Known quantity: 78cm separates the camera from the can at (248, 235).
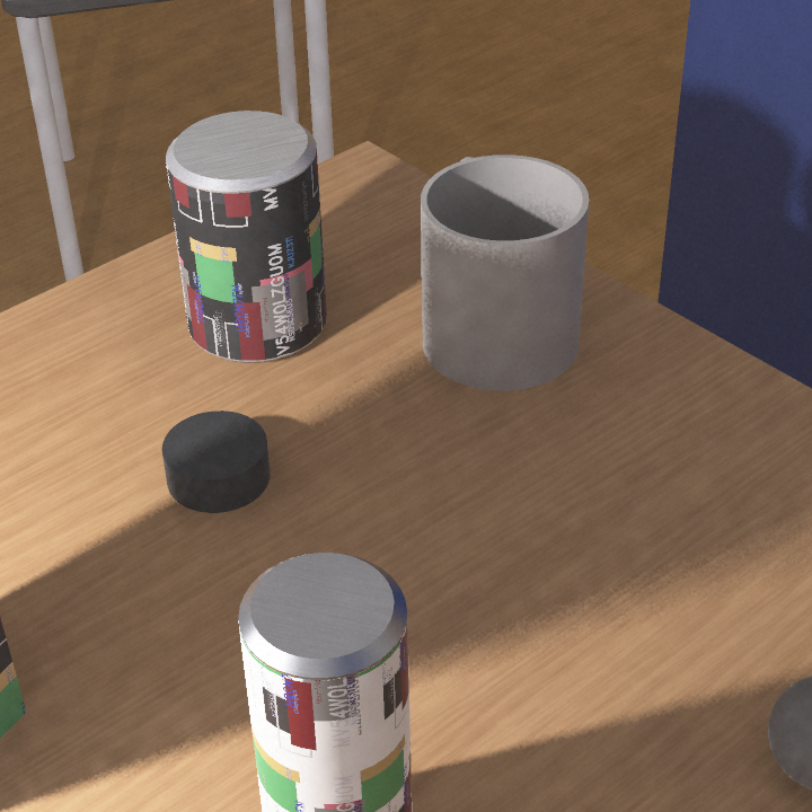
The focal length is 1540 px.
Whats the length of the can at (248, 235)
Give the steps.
Depth ≈ 78.0 cm (given)
Endpoints: (238, 112), (257, 362)
Size in the image = √((257 - 238)² + (362 - 112)²) = 251 px
True size = depth × size in the image / focal length = 78.0 × 251 / 1540 = 12.7 cm
